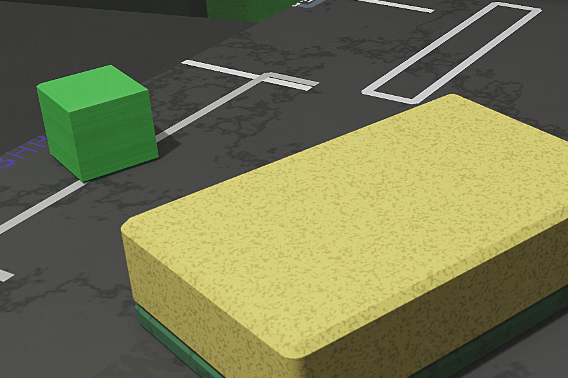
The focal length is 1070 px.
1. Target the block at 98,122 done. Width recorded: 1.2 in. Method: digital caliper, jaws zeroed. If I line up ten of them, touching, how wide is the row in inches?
12
